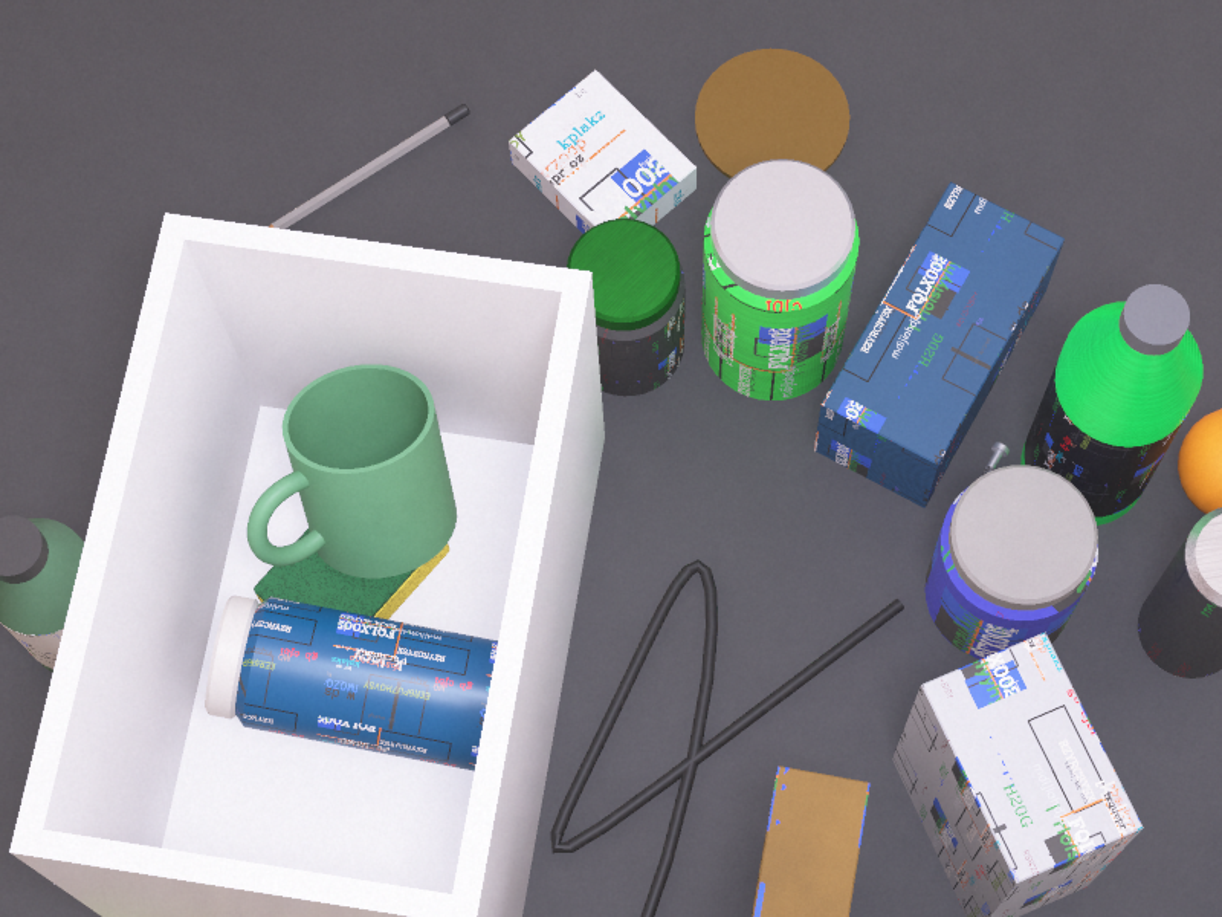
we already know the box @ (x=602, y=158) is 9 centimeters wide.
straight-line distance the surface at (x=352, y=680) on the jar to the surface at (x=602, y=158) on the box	35 centimeters
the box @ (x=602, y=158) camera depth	137 centimeters
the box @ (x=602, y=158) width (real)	9 centimeters
